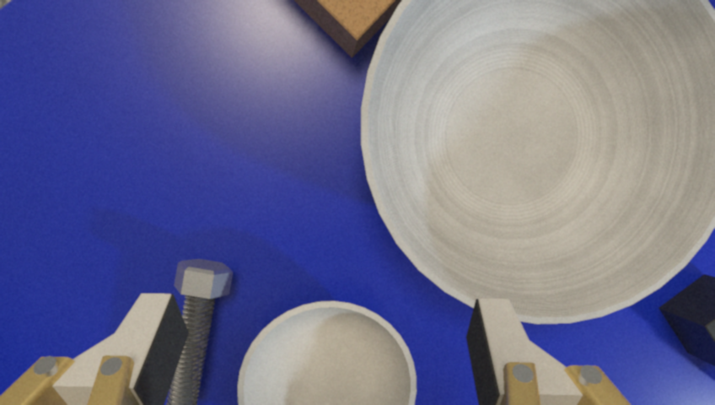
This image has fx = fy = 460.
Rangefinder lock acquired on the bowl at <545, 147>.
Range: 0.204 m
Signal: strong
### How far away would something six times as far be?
1.224 m

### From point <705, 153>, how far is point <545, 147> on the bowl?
0.057 m

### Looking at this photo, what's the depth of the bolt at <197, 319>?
0.185 m

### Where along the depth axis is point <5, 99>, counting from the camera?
0.187 m

